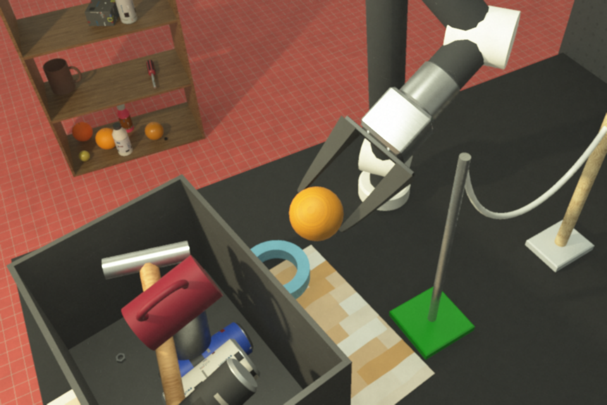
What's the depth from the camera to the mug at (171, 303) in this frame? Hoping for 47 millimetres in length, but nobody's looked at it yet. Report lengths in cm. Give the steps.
Actual size ≈ 11.1 cm
Edges: (134, 332), (207, 274)
Size in pixels = √((207 − 134)² + (332 − 274)²) = 93 px
Focal length ≈ 620 px
Distance from the camera = focal length × actual size ÷ size in pixels = 620 × 11.1 ÷ 93 = 74.0 cm
